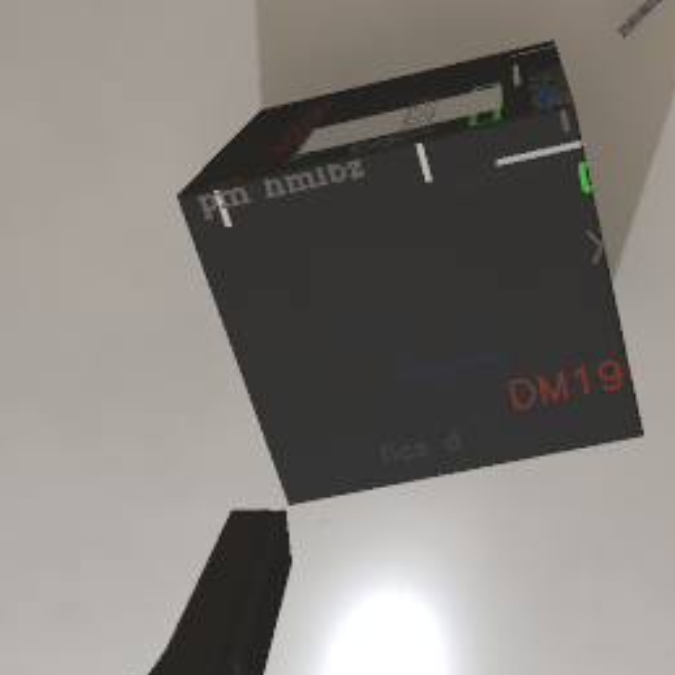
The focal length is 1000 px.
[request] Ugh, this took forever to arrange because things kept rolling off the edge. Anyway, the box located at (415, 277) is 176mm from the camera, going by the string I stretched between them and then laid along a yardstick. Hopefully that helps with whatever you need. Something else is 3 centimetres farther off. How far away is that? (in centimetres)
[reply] 20.6
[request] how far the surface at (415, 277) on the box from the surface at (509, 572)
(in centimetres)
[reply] 13.4
